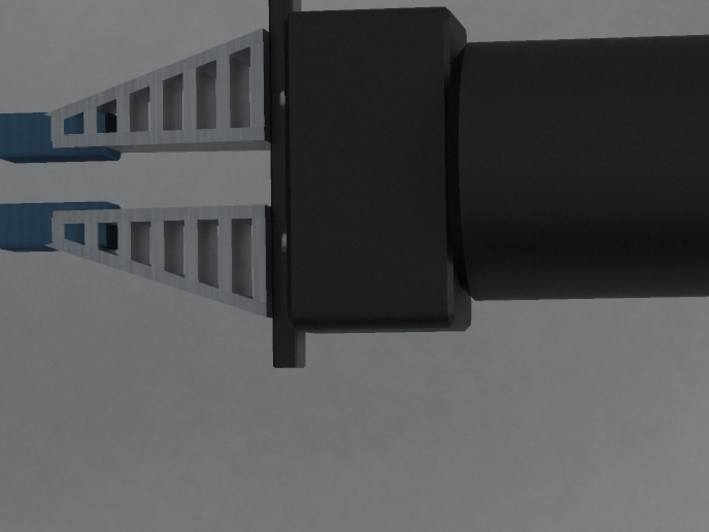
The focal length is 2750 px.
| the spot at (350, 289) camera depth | 0.648 m |
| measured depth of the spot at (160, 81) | 0.667 m |
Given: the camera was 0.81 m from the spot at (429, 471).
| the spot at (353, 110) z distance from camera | 0.63 m |
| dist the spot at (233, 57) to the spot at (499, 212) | 0.078 m |
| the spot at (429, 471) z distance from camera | 0.81 m |
